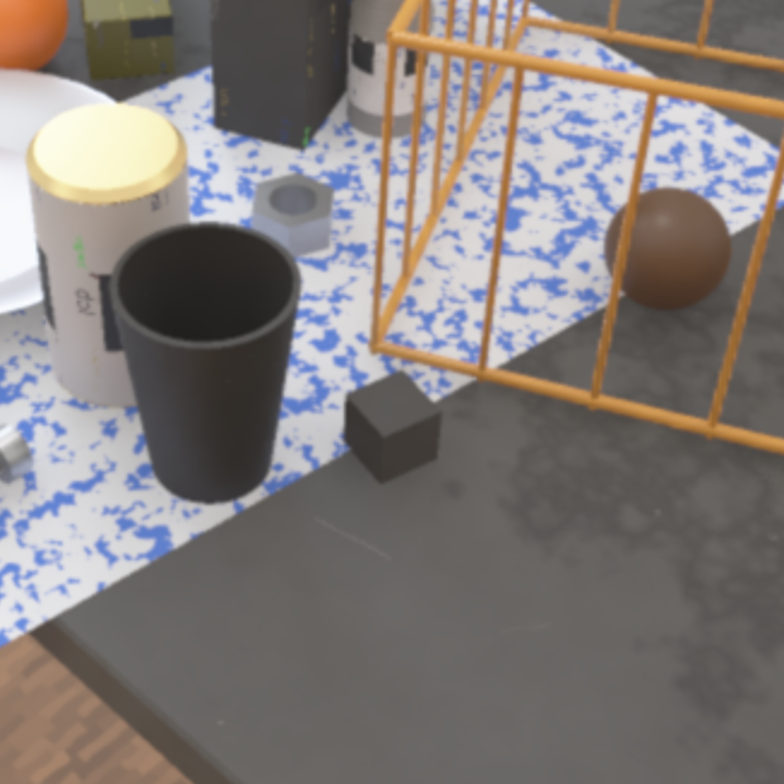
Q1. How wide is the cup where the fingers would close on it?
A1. Around 6 centimetres.

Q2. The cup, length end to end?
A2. Around 11 centimetres.

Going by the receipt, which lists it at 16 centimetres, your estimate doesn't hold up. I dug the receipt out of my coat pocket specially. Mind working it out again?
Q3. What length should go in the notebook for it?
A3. 16 centimetres.

